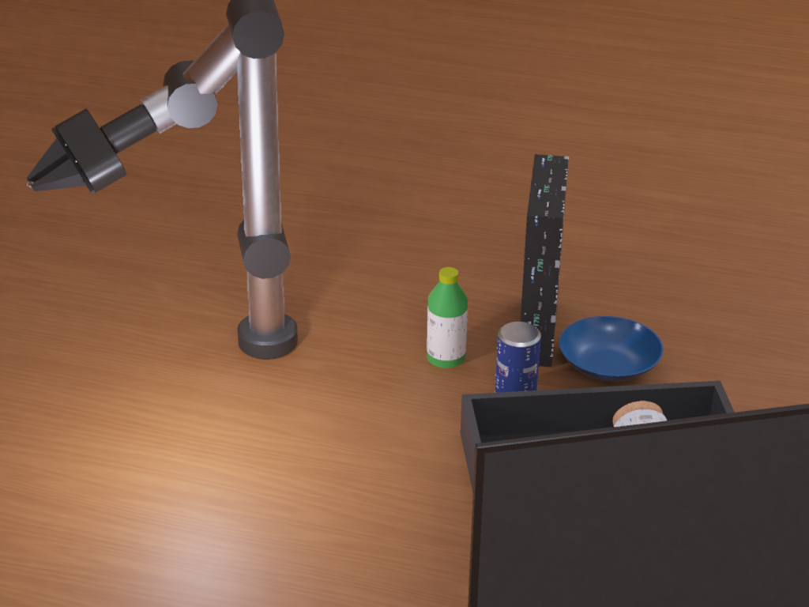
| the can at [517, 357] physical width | 0.06 metres. |
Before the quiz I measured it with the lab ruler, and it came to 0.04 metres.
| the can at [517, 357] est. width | 0.04 metres. |
